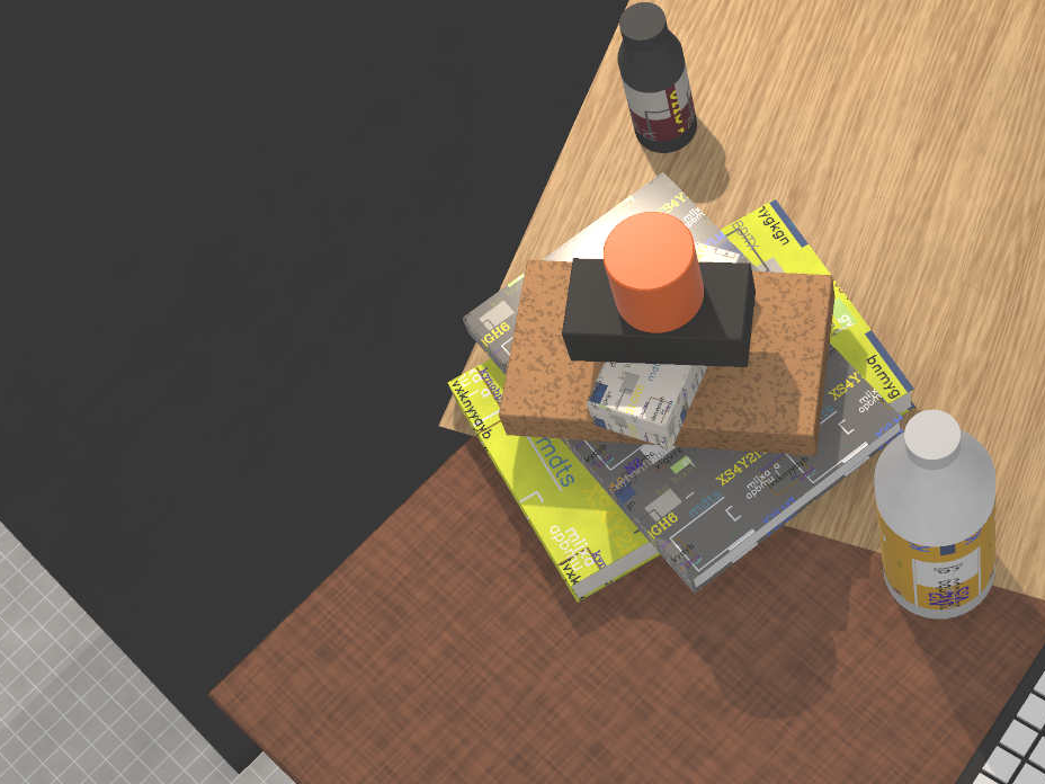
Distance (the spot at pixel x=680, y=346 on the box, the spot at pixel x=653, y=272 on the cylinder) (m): 0.06
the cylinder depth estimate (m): 1.28
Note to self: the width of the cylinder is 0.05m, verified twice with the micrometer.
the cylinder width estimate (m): 0.05
